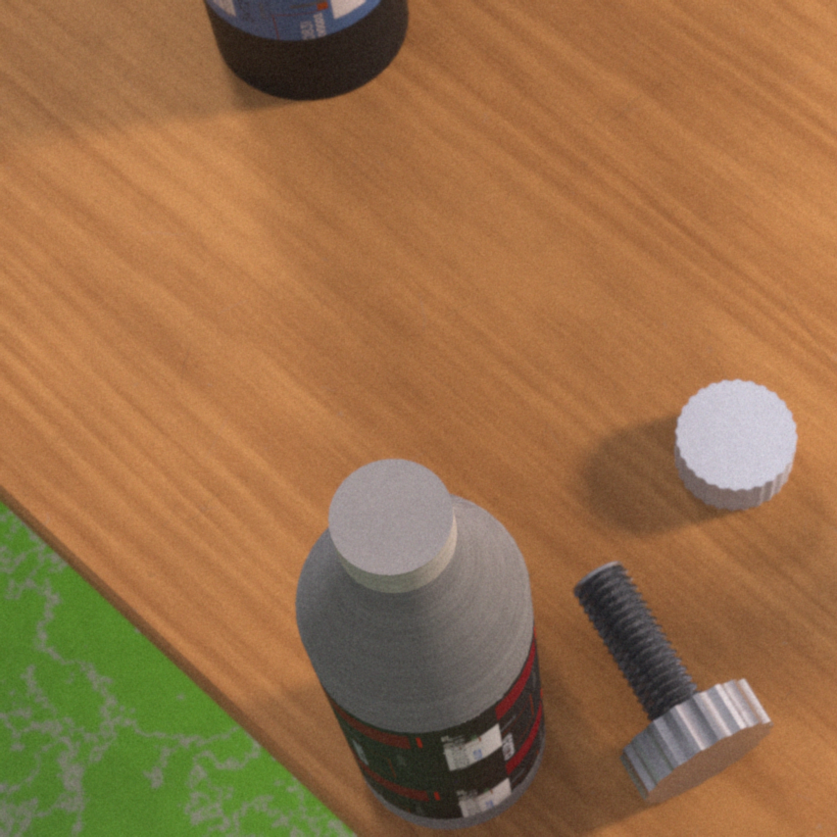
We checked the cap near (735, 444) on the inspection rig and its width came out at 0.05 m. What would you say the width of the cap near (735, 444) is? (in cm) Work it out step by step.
True span ≈ 5.0 cm, as given
There's nothing to calculate: the width is 5.0 cm.
